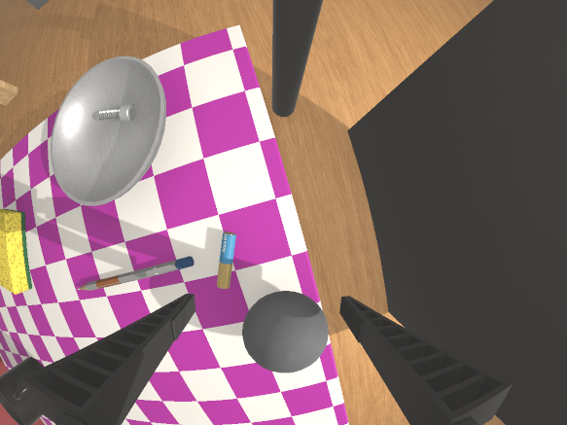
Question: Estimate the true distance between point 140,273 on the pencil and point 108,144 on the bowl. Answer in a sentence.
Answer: It comes to 4.7 inches.

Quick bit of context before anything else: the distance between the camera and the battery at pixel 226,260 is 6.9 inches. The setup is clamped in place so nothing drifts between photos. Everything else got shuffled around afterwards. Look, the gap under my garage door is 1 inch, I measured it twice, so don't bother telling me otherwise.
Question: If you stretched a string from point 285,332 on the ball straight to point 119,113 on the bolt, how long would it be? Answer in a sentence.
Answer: I get 8.3 inches.

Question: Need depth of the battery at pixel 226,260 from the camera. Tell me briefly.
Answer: Based on your figure, 6.9 inches.

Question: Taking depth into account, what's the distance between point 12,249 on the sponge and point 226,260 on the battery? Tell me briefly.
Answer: 10.9 inches

